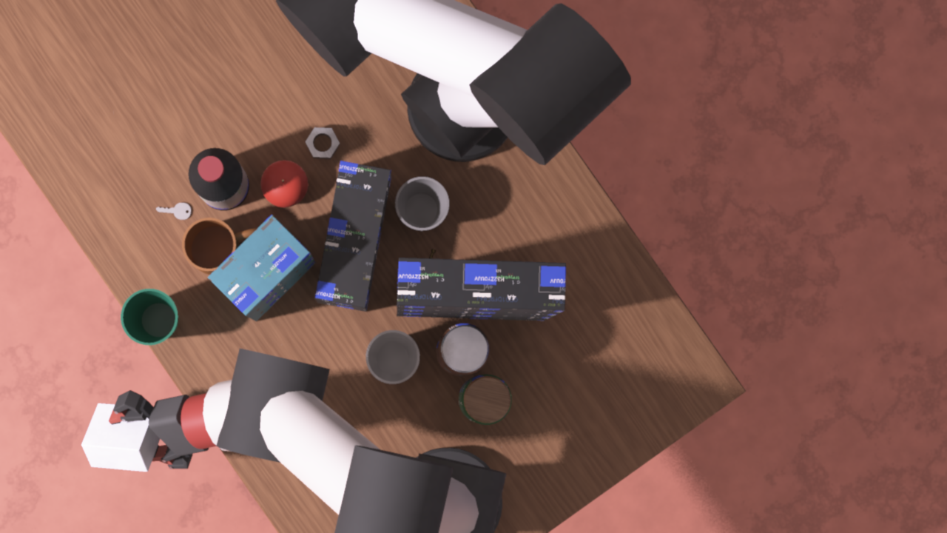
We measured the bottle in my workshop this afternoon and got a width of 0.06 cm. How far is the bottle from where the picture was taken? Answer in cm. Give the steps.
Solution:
0.06 cm can't be right, so I'll go by the picture.
True span ≈ 6.4 cm
Endpoints: (201, 197), (237, 160)
Span in pixels = √((237 − 201)² + (197 − 160)²) = 52 px
Focal length ≈ 1810 px
Distance from the camera = focal length × true span ÷ span in pixels = 1810 × 6.4 ÷ 52 = 222.8 cm
